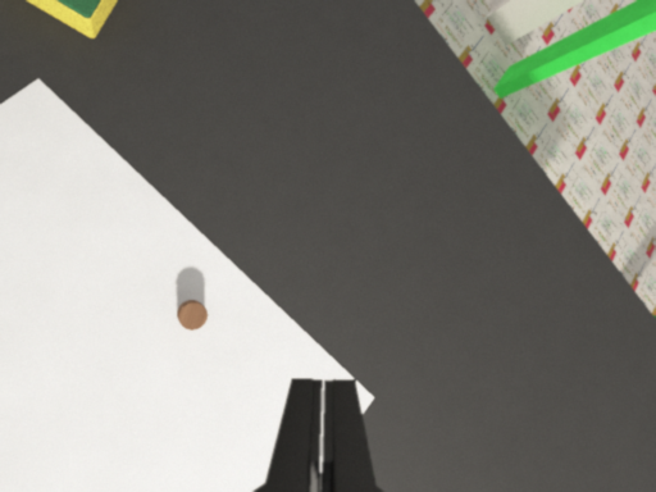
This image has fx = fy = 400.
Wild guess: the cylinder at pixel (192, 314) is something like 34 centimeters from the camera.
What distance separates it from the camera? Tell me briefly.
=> About 37.9 centimeters from the camera.
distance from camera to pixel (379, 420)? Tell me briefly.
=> 49.1 centimeters, roughly.
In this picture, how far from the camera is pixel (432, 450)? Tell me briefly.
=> 52.4 centimeters.
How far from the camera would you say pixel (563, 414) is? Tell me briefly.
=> Depth: 63.4 centimeters.
